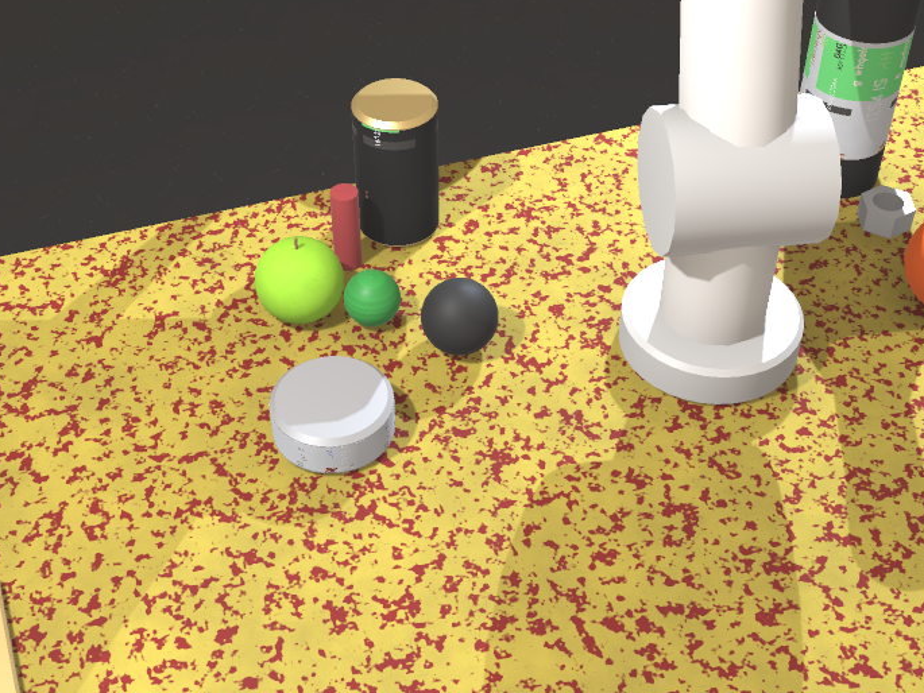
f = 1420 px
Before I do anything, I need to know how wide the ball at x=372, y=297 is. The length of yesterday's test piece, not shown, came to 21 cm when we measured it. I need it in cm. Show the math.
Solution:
Distance from the camera ≈ 104.5 cm
Edges: (344, 297), (399, 297)
Size in the image = 399 - 344 = 55 px
Actual size = distance from the camera × size in the image / focal length = 104.5 × 55 / 1420 = 4.0 cm
